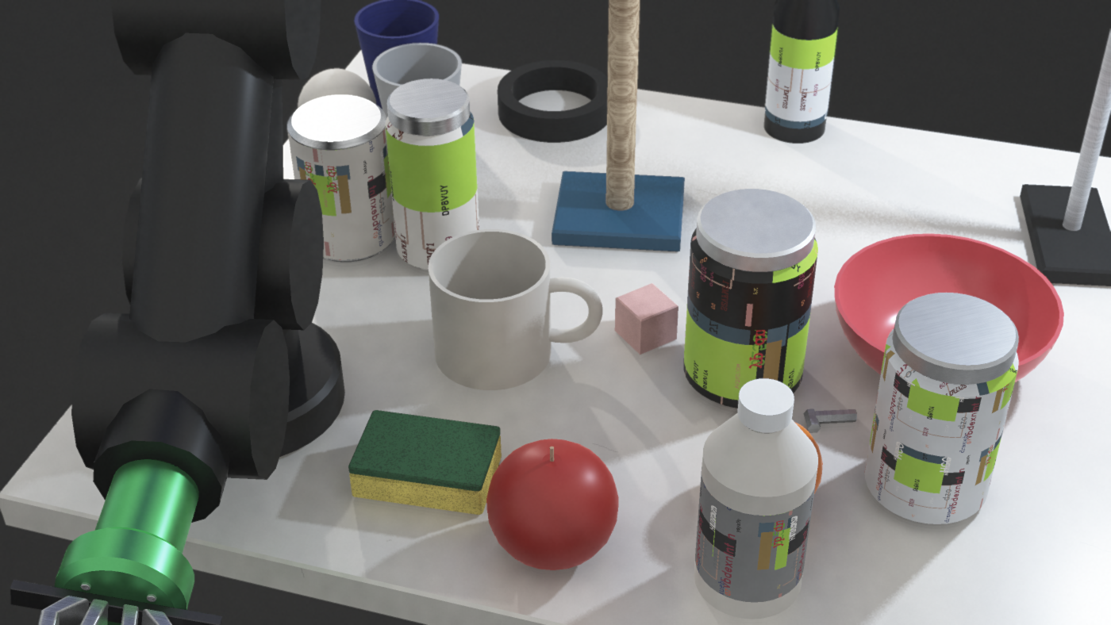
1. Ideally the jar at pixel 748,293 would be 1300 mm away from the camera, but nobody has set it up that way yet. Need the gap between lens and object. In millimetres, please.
973
